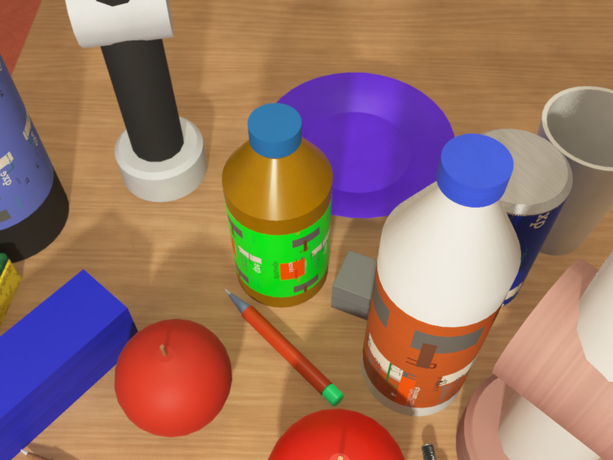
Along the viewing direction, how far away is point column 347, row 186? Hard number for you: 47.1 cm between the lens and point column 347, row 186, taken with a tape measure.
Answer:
It's 47.1 cm away.
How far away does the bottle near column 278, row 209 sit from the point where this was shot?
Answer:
34.3 cm from the camera.
